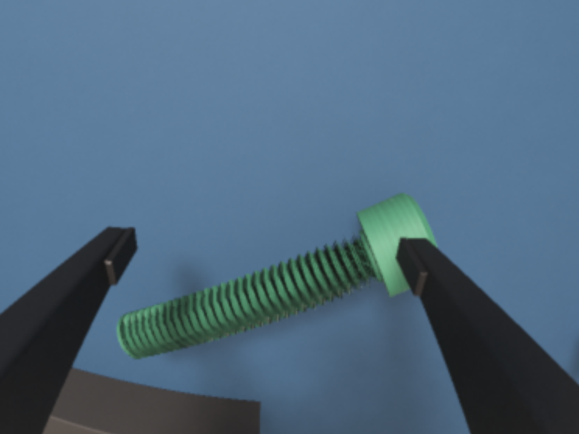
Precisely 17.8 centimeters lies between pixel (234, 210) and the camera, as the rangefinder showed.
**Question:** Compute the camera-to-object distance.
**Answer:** 17.8 centimeters

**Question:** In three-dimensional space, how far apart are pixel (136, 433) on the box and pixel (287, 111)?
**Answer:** 21.4 centimeters

